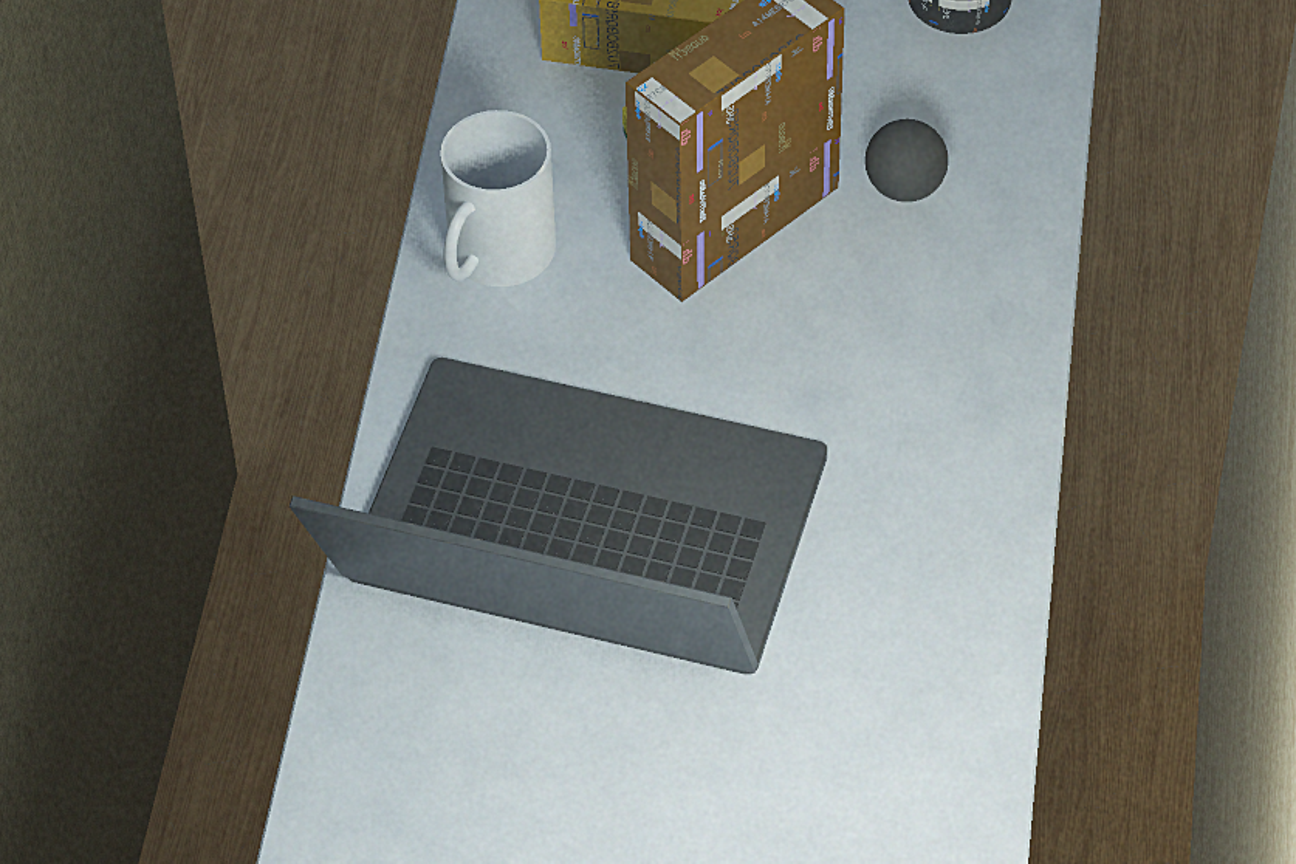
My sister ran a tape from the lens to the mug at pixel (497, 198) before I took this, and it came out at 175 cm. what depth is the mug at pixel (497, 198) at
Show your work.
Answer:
Distance = 175.0 cm (from the question)
Answer: 175.0 cm
